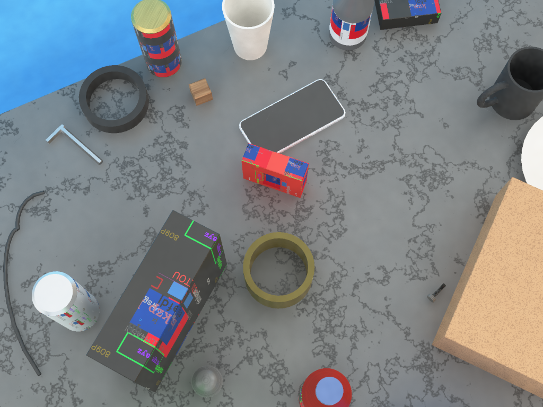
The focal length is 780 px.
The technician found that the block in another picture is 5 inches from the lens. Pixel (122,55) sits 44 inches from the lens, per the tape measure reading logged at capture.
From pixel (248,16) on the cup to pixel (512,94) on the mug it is 12 inches.
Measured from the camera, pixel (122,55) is 44 inches away.
